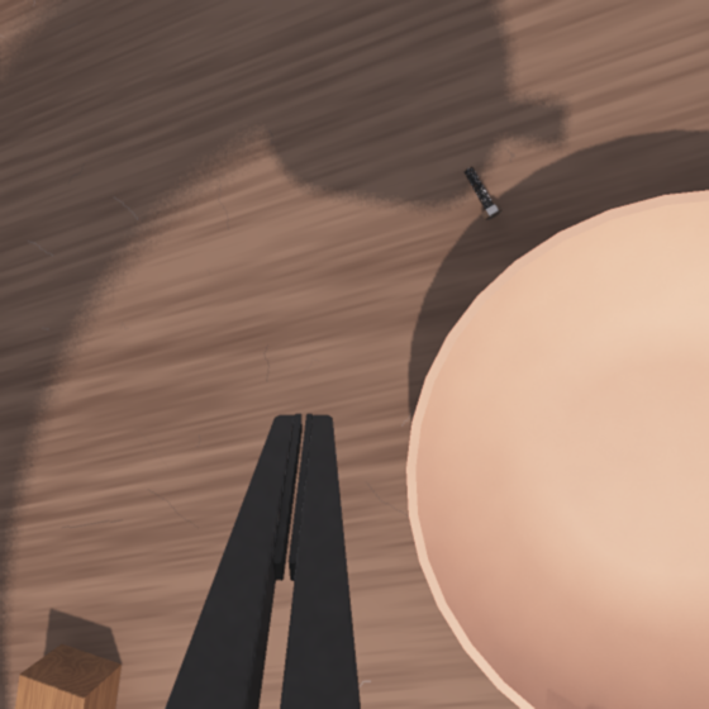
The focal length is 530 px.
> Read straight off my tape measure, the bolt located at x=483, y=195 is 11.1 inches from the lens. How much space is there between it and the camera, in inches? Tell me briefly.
It's 11.1 inches away.
